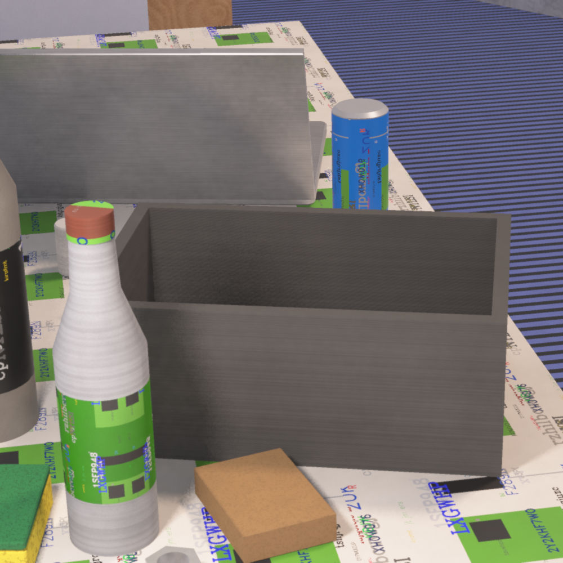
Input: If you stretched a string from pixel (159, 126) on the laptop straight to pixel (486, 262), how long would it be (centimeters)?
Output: approx. 40.4 centimeters
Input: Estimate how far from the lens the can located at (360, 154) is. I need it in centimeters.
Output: approx. 143.7 centimeters
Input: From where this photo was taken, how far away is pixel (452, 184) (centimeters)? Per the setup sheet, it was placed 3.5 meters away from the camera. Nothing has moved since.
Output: 350 centimeters
